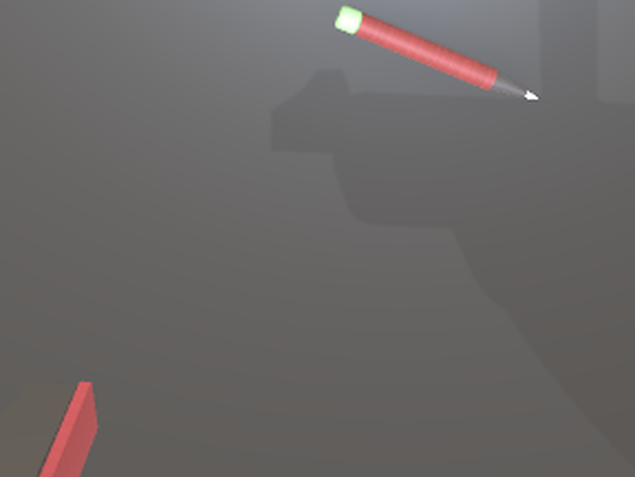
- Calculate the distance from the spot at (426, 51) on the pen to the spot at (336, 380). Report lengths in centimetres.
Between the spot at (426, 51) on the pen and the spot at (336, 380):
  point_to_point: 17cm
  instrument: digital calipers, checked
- 17cm
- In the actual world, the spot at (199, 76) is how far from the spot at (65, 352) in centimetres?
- approximately 15.8cm
